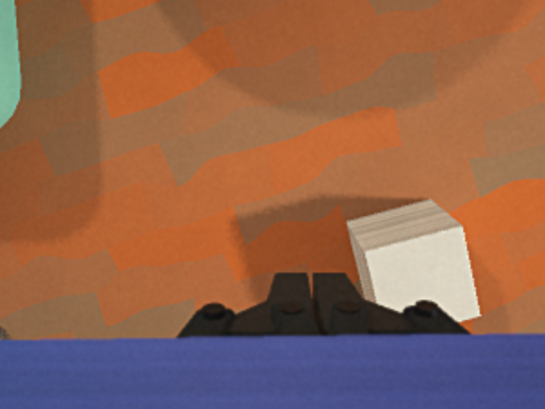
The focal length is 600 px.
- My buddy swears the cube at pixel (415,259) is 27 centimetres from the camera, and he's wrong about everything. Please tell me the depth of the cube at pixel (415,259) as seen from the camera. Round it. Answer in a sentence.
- Along the camera's viewing axis, the cube at pixel (415,259) is 23 centimetres out.
